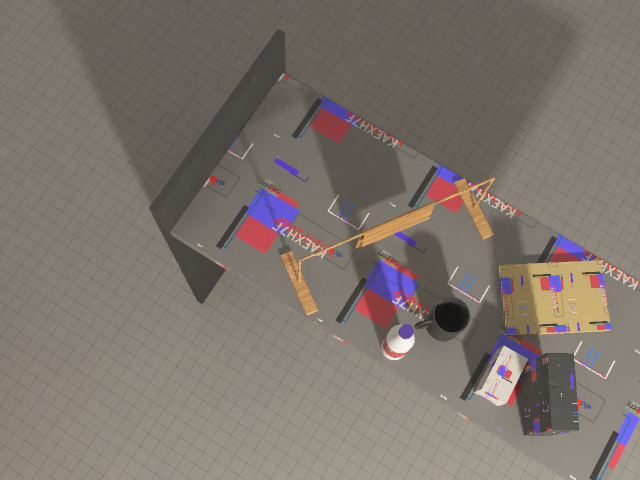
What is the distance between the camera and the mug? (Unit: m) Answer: 2.03
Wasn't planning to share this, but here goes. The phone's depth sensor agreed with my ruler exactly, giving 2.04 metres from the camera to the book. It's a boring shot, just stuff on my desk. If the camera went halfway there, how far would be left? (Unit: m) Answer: 1.02
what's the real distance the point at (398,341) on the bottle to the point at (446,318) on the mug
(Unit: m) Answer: 0.23
